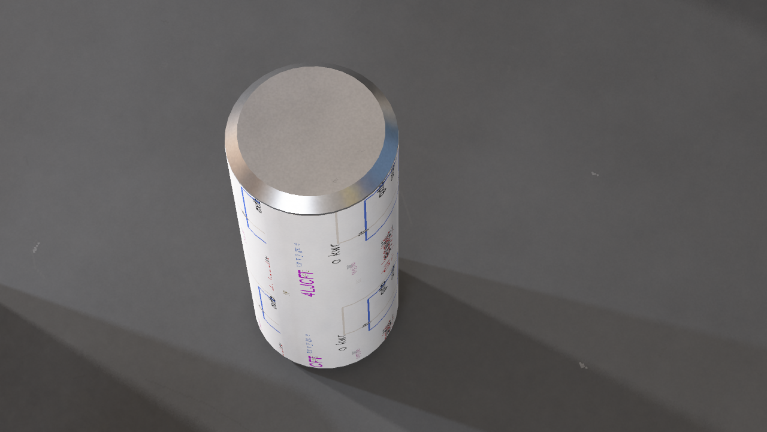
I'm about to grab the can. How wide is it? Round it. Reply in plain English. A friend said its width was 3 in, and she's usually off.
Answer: The can: about 2 in.
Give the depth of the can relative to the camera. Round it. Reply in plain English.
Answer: 20 in, roughly.
